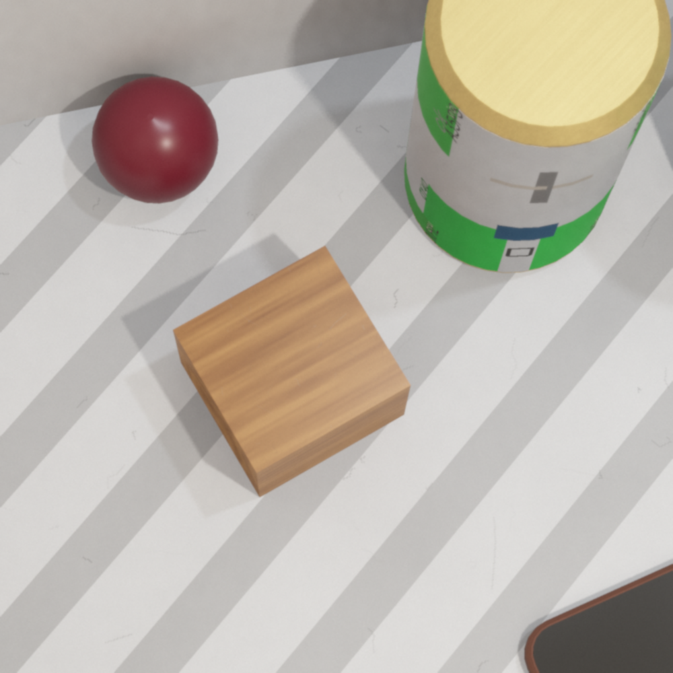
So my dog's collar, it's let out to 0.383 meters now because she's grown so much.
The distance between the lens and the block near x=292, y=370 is 0.58 meters.
